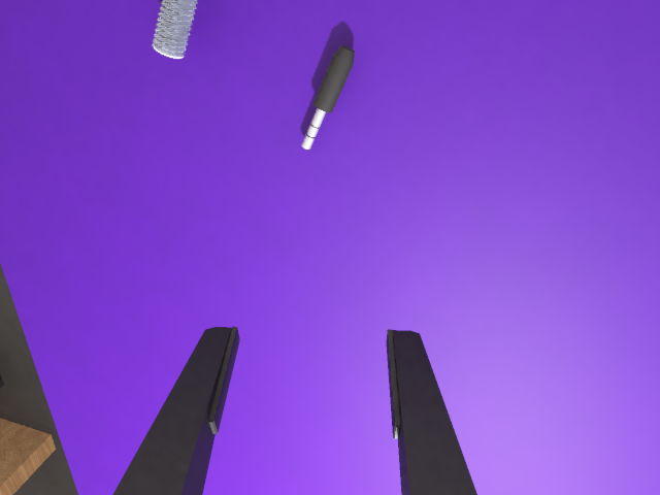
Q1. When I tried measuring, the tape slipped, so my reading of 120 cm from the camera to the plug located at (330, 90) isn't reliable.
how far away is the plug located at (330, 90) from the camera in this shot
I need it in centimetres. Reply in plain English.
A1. I'd say 28.6 cm.

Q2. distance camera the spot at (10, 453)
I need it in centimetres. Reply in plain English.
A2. It's about 180.9 cm away.

